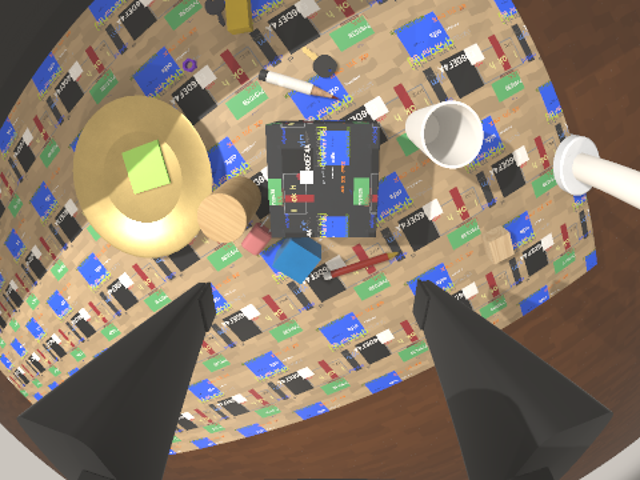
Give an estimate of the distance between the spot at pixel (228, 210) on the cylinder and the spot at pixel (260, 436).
Straight line: 1741 millimetres.

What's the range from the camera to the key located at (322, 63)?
Around 354 millimetres.

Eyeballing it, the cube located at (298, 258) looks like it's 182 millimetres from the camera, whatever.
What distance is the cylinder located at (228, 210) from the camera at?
337 millimetres, roughly.

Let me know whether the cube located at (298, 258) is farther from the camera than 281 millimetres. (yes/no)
Yes

